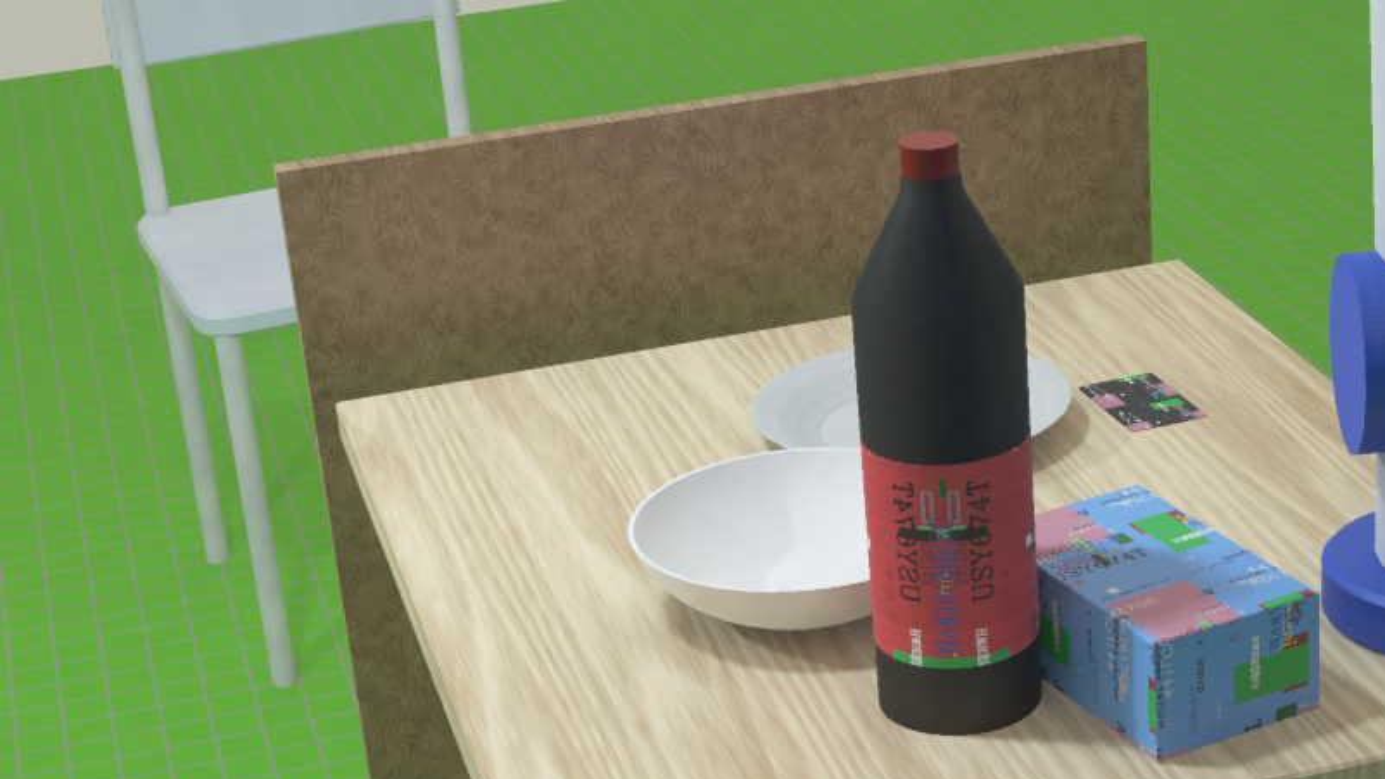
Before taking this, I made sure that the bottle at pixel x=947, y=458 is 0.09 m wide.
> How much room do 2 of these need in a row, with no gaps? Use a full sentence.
Going by the figure you gave, it's 0.18 m.
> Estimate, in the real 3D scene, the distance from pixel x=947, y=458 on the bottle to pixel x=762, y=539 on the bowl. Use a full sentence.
Pixel x=947, y=458 on the bottle and pixel x=762, y=539 on the bowl are 0.31 m apart.
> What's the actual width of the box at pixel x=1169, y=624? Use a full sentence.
The width across the box at pixel x=1169, y=624 works out to 0.15 m.
